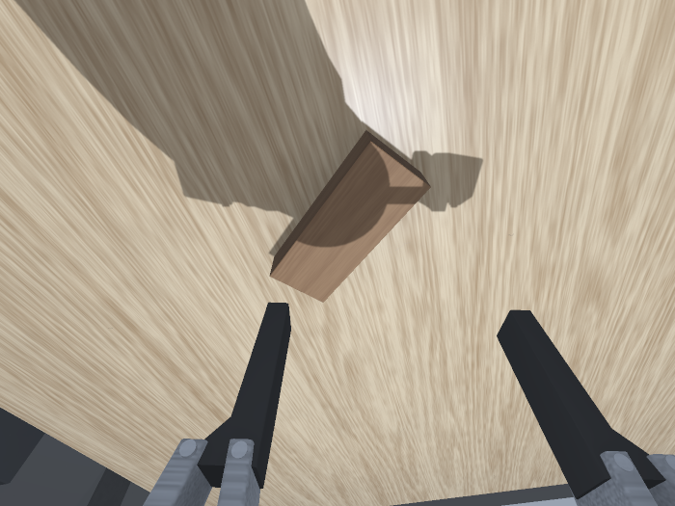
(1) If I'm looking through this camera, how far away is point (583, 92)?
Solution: Roughly 185 millimetres.
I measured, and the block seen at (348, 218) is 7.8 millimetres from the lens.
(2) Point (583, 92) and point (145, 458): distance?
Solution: About 643 millimetres.
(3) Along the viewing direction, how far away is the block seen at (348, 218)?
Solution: About 200 millimetres, going by the photo. Is 7.8 millimetres a typo?
